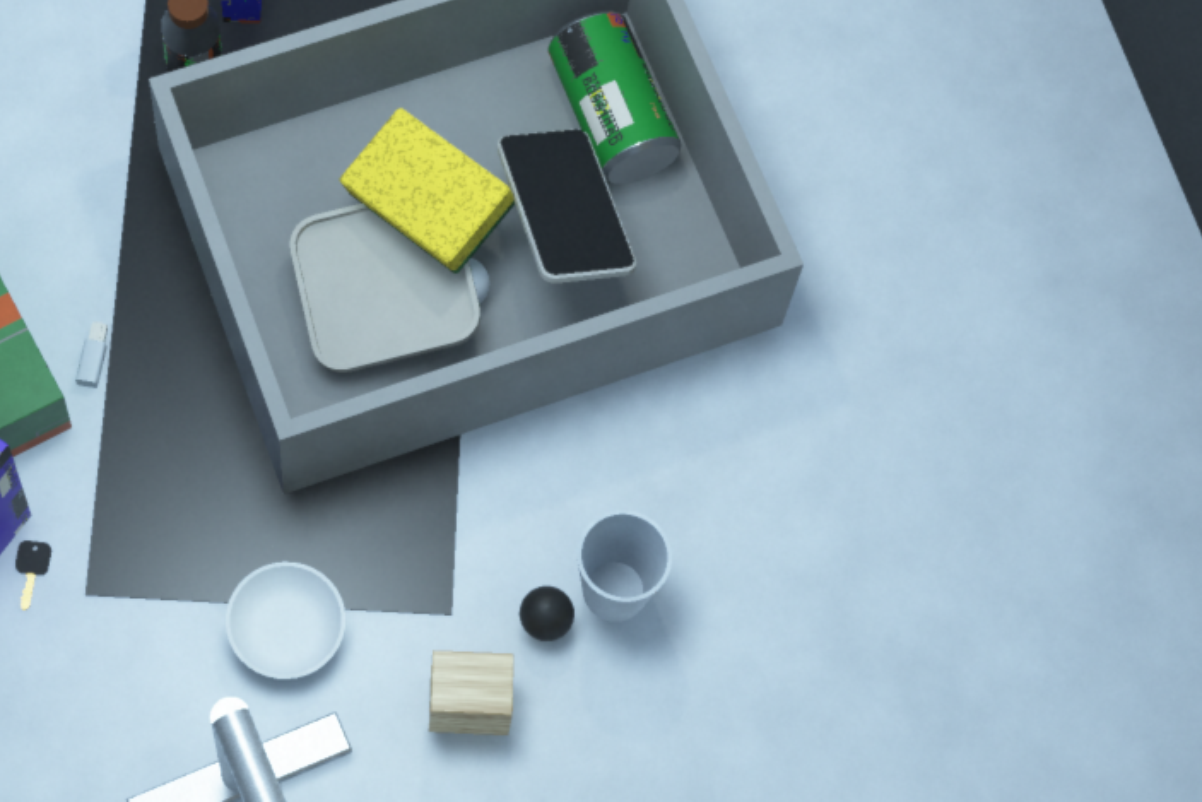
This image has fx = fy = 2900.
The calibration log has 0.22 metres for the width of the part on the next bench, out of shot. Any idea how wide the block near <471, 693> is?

Something like 0.06 metres.

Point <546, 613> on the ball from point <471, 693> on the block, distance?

Looks like 0.09 metres.

